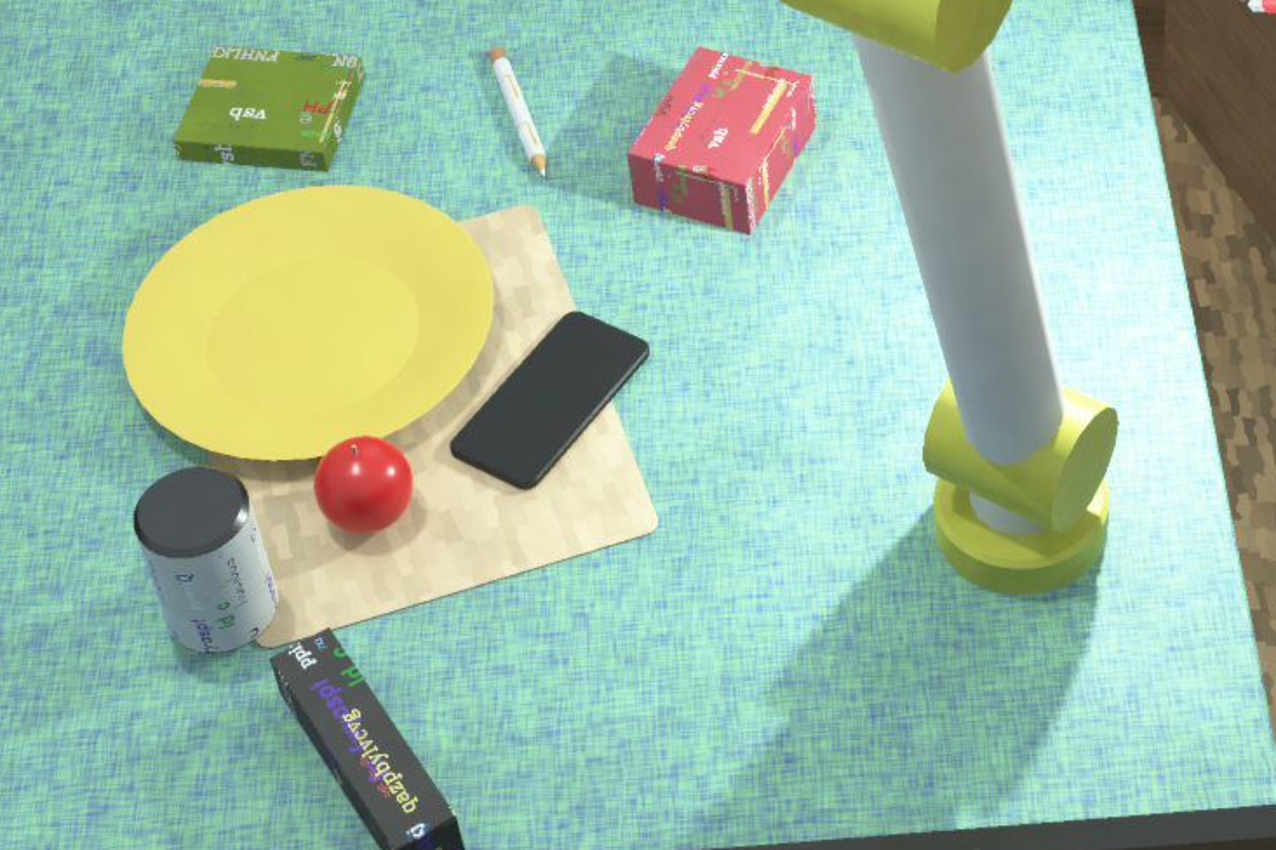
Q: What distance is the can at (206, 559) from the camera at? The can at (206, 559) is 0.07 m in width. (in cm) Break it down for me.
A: Real size ~ 7.0 cm (your figure)
Opposite edges: (152, 578), (262, 541)
Size in pixels = sqrt((262 - 152)**2 + (578 - 541)**2) = 116 px
Focal length ~ 2950 px
Depth = focal length * real size / size in pixels = 2950 * 7.0 / 116 = 178.0 cm
